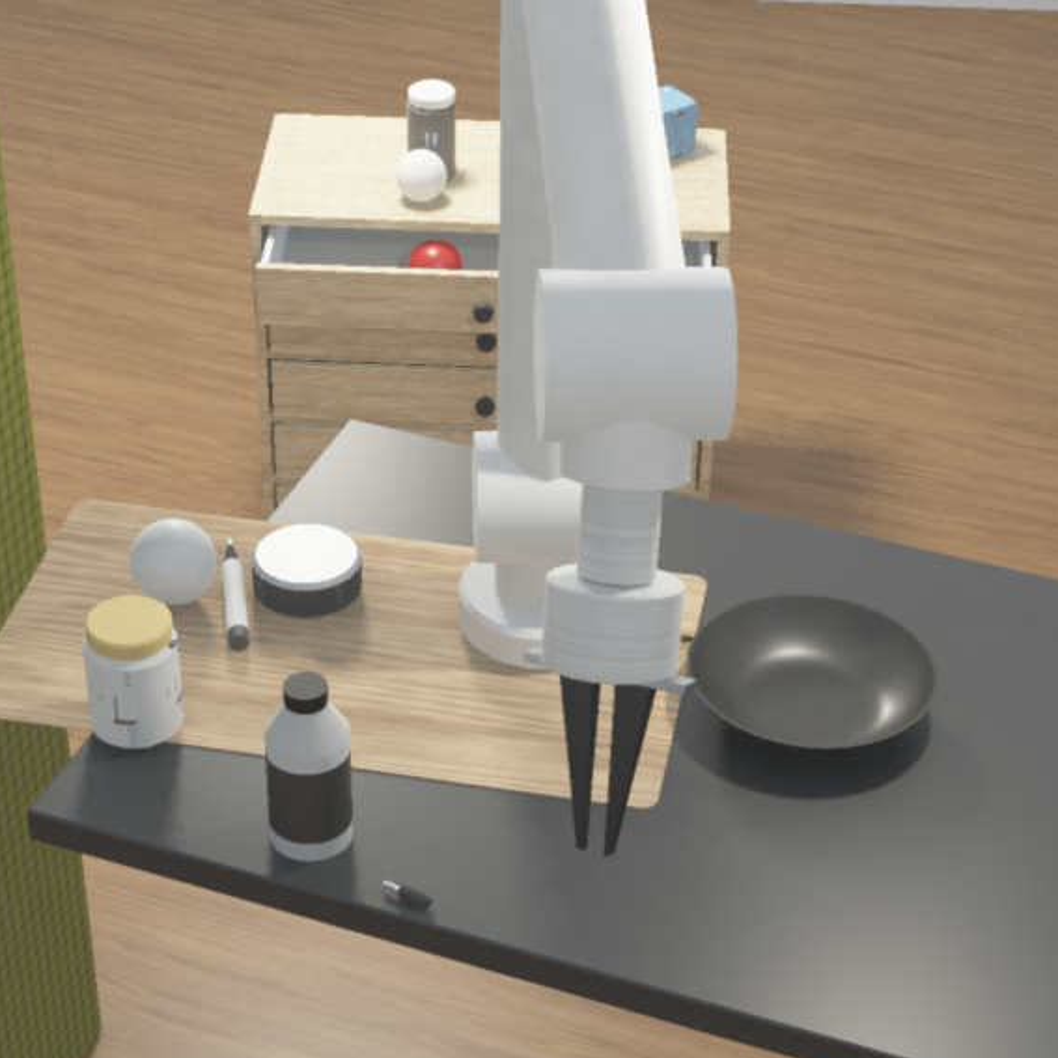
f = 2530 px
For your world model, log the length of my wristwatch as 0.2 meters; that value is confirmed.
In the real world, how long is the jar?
About 0.11 meters.

